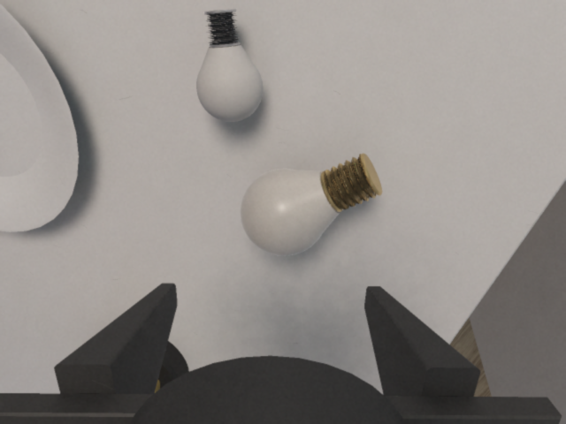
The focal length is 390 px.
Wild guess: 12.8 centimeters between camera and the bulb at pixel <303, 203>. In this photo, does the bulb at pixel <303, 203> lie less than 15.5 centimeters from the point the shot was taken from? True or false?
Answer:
false
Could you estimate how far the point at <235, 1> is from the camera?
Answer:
21.3 centimeters
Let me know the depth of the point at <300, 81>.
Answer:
22.5 centimeters
